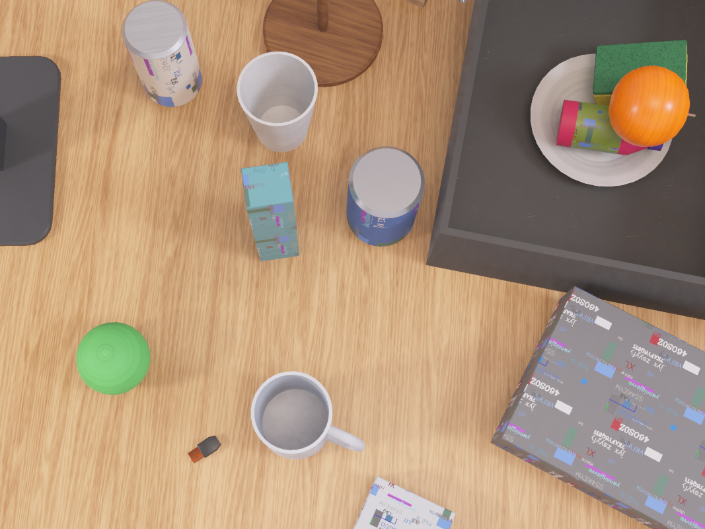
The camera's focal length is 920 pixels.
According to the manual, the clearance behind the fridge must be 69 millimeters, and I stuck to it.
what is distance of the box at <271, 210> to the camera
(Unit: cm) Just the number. 82.1
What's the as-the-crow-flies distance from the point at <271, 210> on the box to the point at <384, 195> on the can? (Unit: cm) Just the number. 12.4
